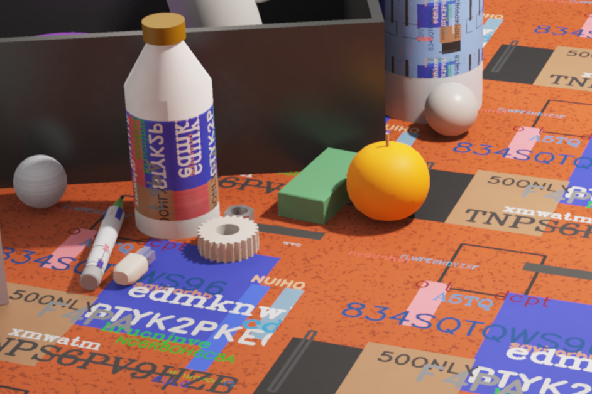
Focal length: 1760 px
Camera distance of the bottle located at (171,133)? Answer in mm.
1229 mm.
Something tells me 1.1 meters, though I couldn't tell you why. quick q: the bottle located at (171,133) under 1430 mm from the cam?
Yes.
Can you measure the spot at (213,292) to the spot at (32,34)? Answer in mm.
498 mm.
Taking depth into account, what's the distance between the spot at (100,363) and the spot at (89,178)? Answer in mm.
264 mm.
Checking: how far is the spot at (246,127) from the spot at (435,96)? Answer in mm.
158 mm.
